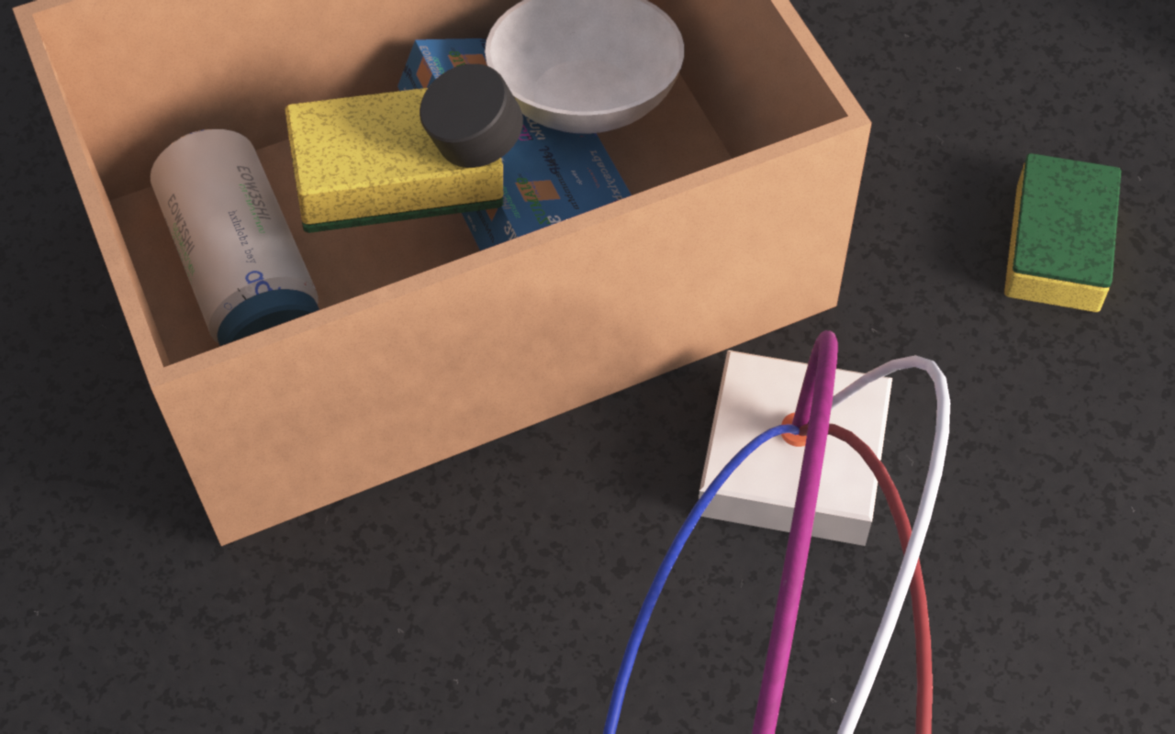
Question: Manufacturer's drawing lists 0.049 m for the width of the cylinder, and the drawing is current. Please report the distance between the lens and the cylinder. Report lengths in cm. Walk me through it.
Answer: Physical size ≈ 4.9 cm (as stated)
Edge pixels: (433, 141), (510, 90)
Apparent size = √((510 − 433)² + (141 − 90)²) = 92 px
Focal length ≈ 1770 px
Depth = focal length × physical size / apparent size = 1770 × 4.9 / 92 = 94.3 cm
